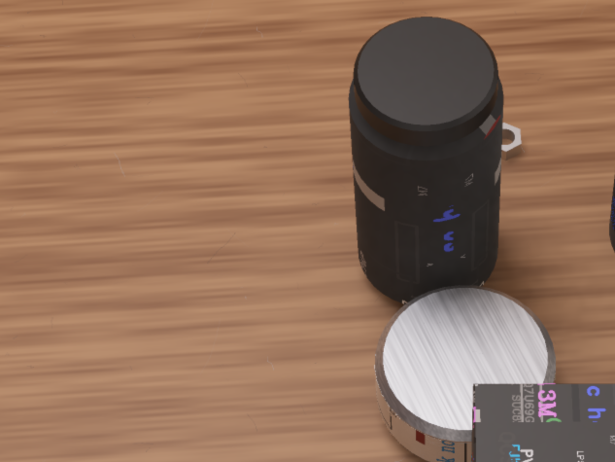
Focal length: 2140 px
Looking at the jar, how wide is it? That'd be about 7 centimetres.
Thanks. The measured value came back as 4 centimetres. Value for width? 4 centimetres
